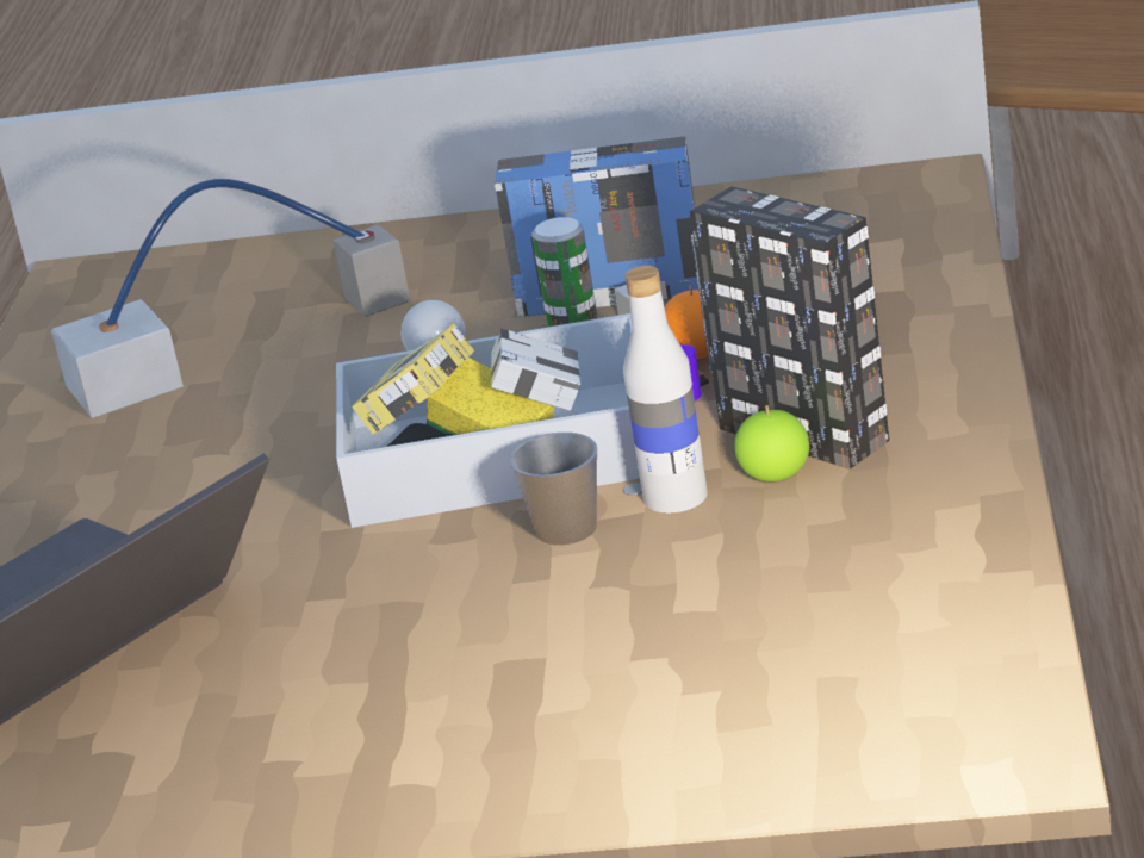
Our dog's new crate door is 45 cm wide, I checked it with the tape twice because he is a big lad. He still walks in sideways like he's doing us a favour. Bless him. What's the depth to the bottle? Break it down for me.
Physical size ≈ 5.8 cm
Opposite edges: (627, 393), (691, 384)
Size in the image = sqrt((691 - 627)^2 + (393 - 384)^2) = 65 px
Focal length ≈ 2740 px
Distance = focal length * physical size / size in the image = 2740 * 5.8 / 65 = 244.5 cm
